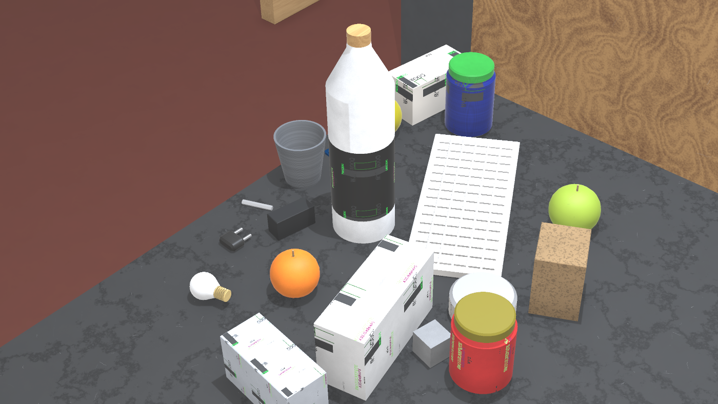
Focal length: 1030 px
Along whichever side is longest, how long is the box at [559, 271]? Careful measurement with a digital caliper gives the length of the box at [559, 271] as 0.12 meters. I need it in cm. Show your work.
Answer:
True span = 12.0 cm (from the question)
Answer: 12.0 cm
